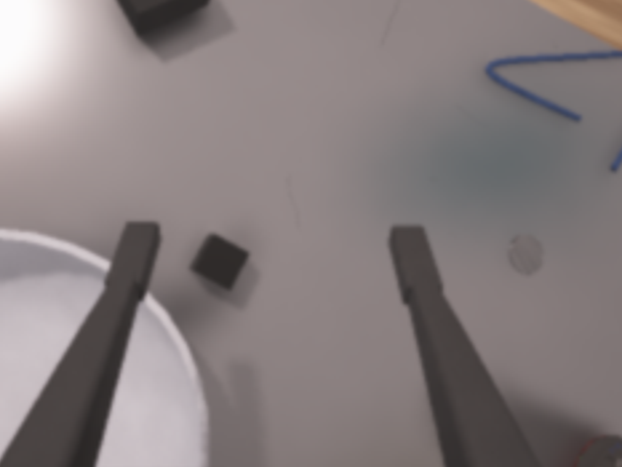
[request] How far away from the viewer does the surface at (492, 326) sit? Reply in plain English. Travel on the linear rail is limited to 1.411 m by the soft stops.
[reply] The surface at (492, 326) is at a depth of 0.307 m.
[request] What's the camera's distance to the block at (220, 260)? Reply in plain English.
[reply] Along the camera's viewing axis, the block at (220, 260) is 0.241 m out.
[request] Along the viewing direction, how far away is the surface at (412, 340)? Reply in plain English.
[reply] The z-distance from the camera to the surface at (412, 340) is 0.291 m.
